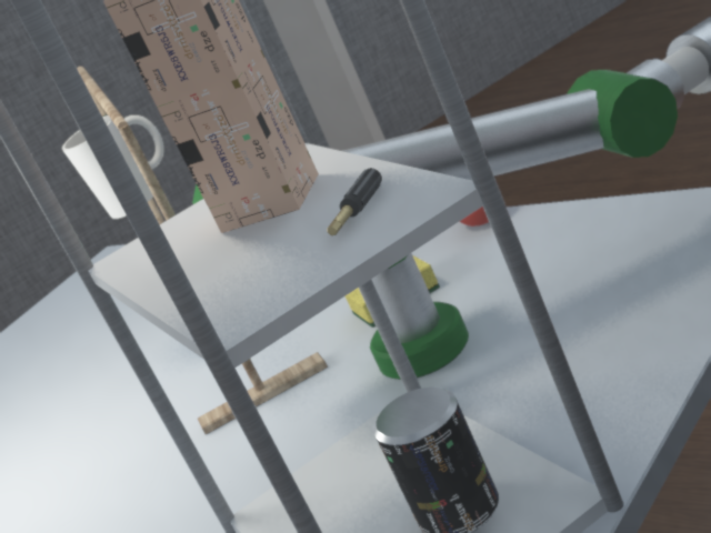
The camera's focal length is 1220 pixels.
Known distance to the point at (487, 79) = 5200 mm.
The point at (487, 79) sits 5200 mm from the camera.
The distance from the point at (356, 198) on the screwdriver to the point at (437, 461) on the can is 263 mm.
